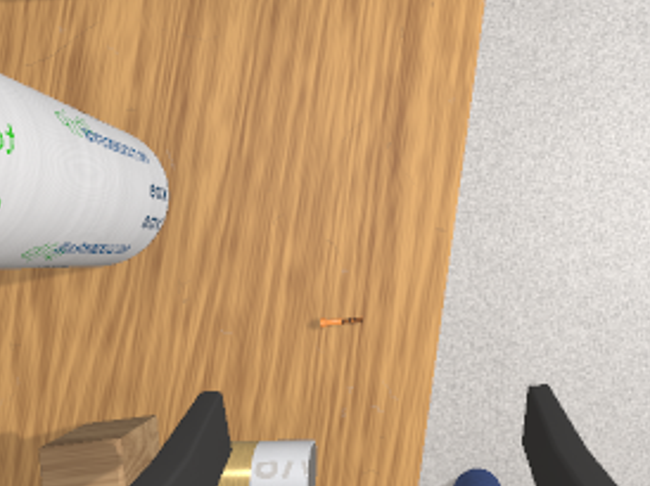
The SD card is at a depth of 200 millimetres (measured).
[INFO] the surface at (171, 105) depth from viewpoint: 257 millimetres.
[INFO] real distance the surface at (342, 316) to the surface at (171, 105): 132 millimetres.
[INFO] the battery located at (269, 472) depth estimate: 218 millimetres.
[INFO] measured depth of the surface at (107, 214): 206 millimetres.
